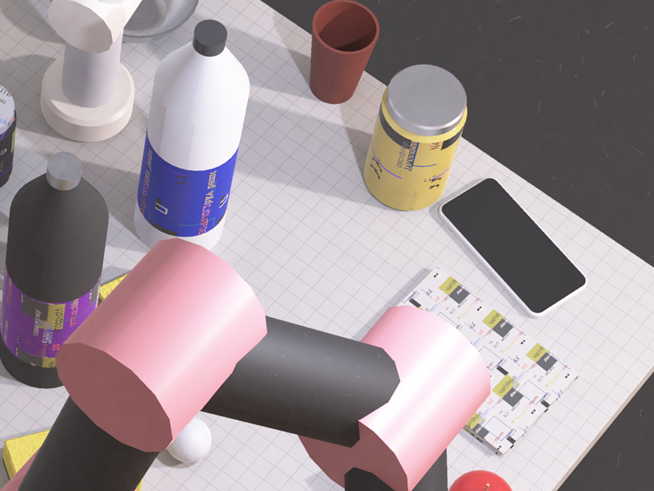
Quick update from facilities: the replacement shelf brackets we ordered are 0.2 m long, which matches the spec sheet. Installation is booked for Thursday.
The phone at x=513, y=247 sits 3 m from the camera.
